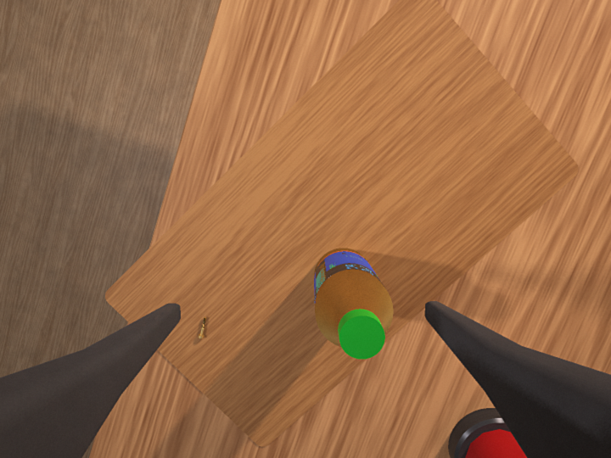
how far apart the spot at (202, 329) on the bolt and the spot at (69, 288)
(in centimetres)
roughly 92.3 centimeters
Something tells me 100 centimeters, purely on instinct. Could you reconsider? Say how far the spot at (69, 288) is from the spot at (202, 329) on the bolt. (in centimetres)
roughly 92.3 centimeters
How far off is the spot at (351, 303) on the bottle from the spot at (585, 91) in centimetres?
roughly 32.5 centimeters
